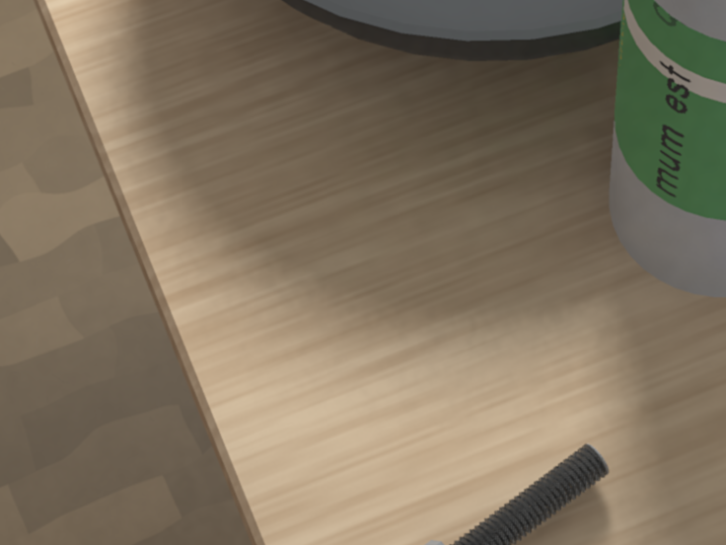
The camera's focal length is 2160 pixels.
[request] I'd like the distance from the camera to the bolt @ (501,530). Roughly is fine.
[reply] 53 centimetres
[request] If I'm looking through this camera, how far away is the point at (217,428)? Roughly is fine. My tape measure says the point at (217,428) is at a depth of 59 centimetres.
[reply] 59 centimetres
